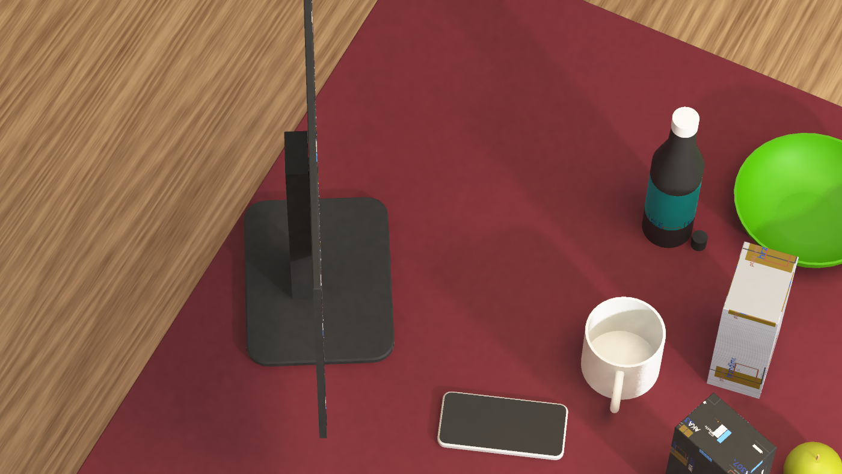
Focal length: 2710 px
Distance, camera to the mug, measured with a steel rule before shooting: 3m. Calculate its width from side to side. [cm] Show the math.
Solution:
Depth: about 300.0 cm (from the question)
Opposite edges: (582, 347), (660, 362)
Span in pixels = sqrt((660 - 582)^2 + (362 - 347)^2) = 79 px
Real span = depth * span in pixels / focal length = 300.0 * 79 / 2710 = 8.7 cm
